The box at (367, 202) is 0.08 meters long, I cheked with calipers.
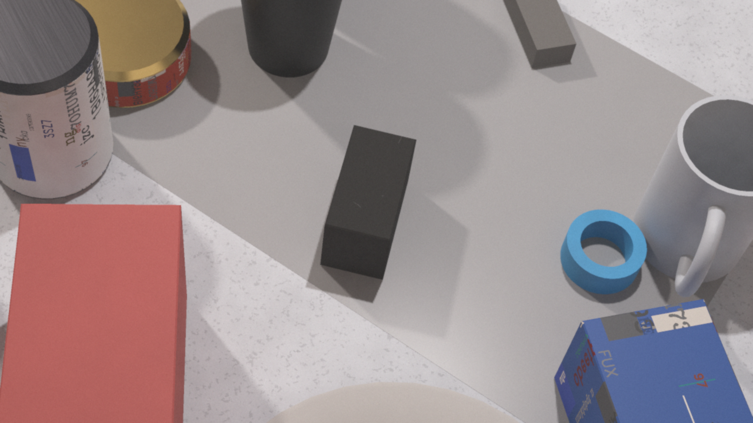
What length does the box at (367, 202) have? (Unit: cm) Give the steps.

True span = 8.0 cm (as stated)
Answer: 8.0 cm
